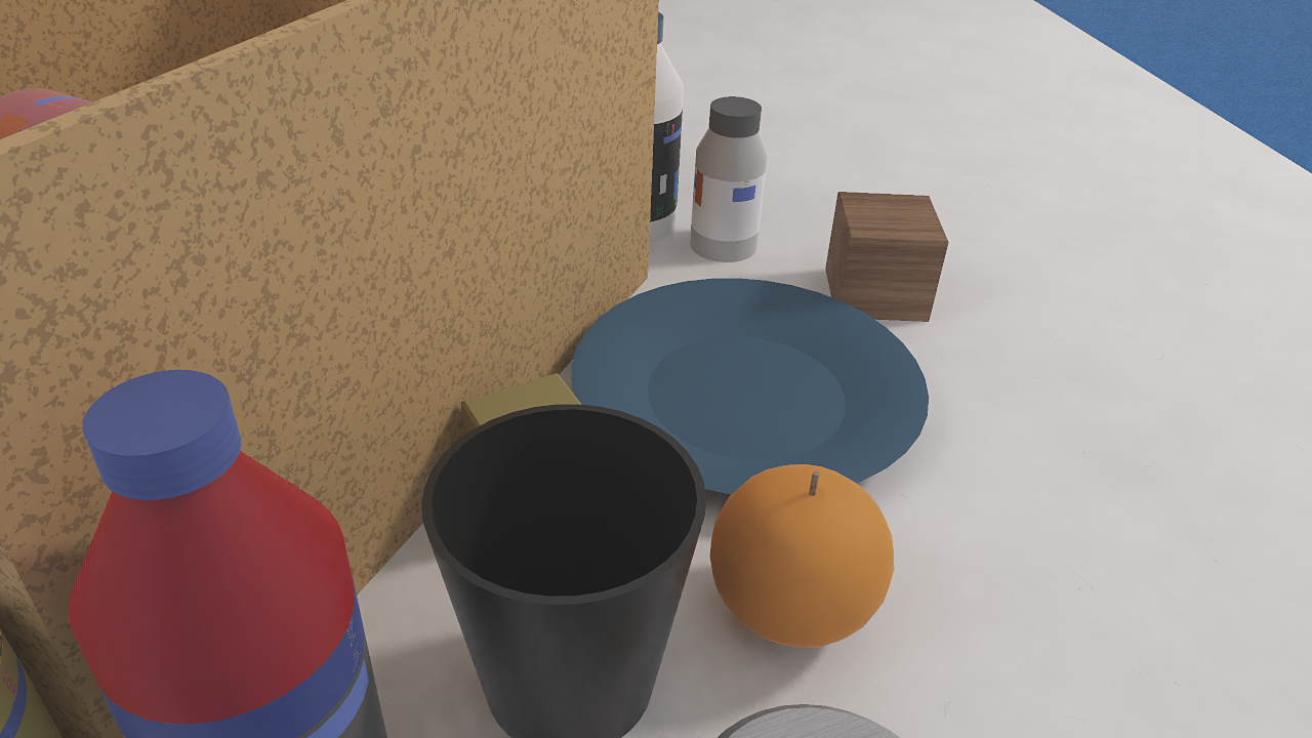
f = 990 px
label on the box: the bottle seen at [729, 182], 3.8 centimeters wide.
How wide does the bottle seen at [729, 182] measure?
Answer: 3.8 centimeters.
